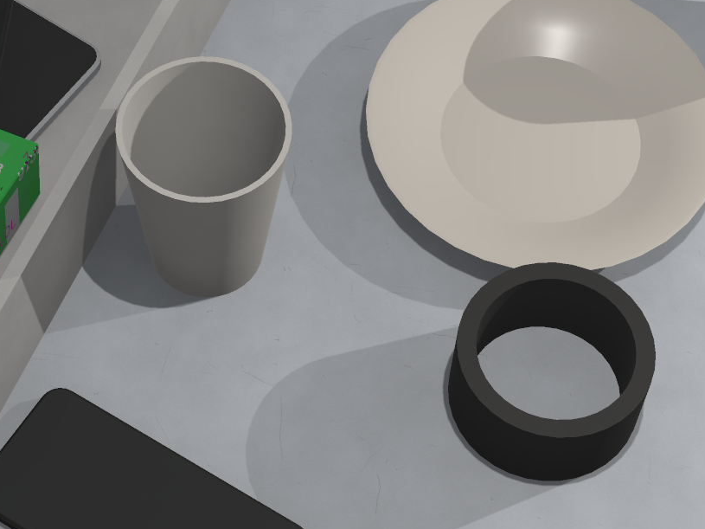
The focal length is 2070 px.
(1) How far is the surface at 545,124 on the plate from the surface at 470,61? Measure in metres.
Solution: 0.055 metres
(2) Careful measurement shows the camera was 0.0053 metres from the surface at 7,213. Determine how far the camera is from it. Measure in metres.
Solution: I think there's been a mix-up: it looks like 1.024 metres, not 0.0053 metres.
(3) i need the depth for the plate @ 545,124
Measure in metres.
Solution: 1.103 metres
